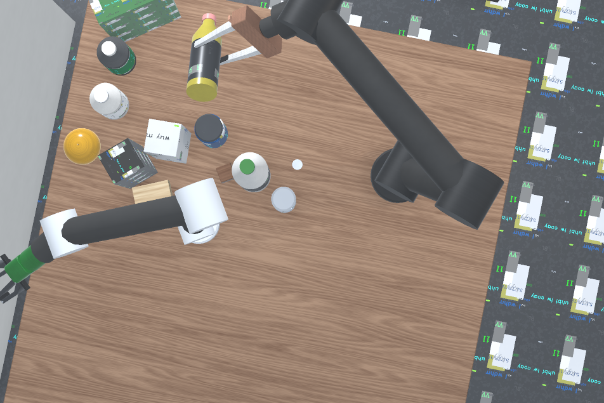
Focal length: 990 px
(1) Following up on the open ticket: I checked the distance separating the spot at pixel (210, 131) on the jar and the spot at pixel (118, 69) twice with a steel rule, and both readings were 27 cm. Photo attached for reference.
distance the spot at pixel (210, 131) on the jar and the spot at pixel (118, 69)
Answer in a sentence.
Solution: As the crow flies, the spot at pixel (210, 131) on the jar to the spot at pixel (118, 69) is 27 cm.
